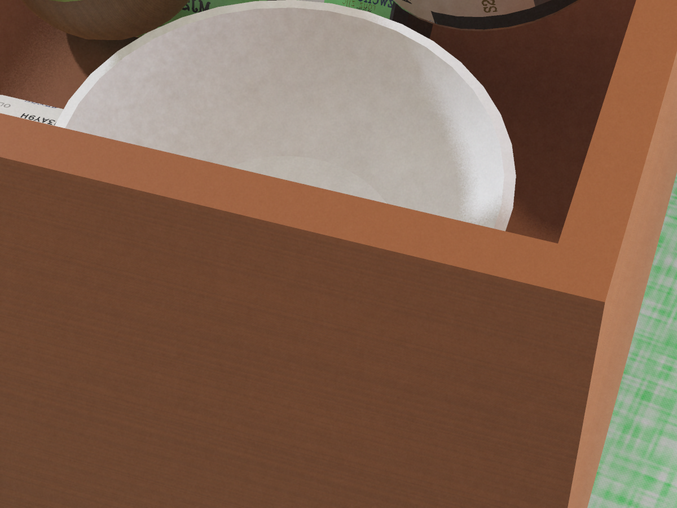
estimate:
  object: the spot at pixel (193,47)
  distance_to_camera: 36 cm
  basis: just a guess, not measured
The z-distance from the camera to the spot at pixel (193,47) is 45.6 cm.
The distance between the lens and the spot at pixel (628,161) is 30.5 cm.
